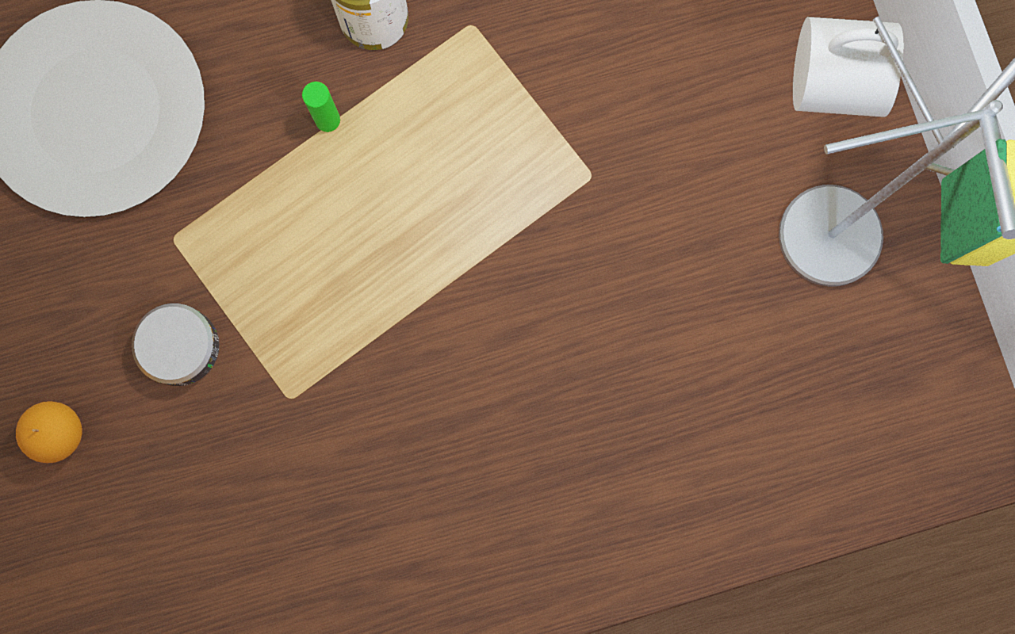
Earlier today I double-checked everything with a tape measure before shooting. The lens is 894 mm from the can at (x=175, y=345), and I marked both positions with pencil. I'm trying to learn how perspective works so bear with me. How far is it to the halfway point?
447 mm
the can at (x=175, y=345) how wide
68 mm
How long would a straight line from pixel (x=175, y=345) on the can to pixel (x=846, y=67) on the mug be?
541 mm
